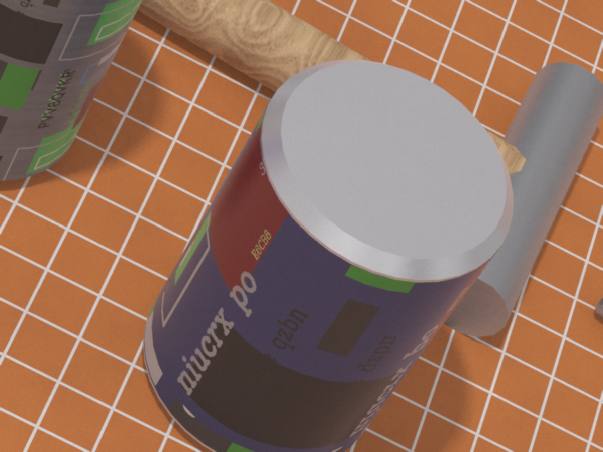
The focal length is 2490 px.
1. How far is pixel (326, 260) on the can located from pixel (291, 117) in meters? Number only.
0.041
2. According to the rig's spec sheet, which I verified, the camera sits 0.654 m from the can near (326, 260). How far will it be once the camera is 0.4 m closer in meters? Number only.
0.254
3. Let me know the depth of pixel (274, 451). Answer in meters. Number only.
0.72
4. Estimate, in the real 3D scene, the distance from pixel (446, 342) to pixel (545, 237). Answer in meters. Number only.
0.052
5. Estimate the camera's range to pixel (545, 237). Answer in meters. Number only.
0.812
